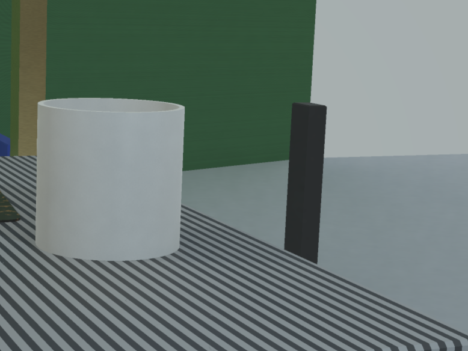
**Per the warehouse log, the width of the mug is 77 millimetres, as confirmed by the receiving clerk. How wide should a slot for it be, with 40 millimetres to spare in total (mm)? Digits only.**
117

